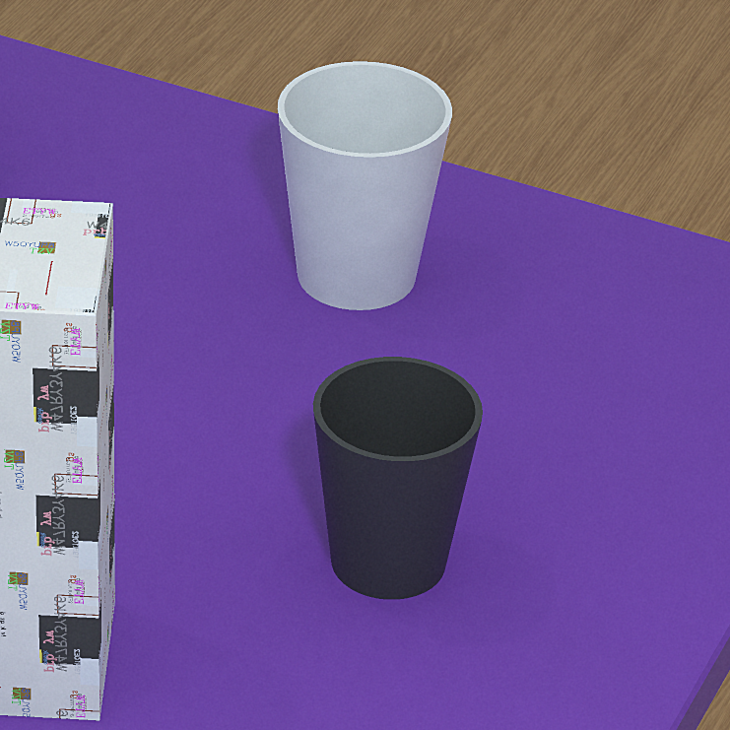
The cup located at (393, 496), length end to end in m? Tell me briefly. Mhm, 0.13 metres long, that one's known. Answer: 0.13 metres, going by the figure you gave.
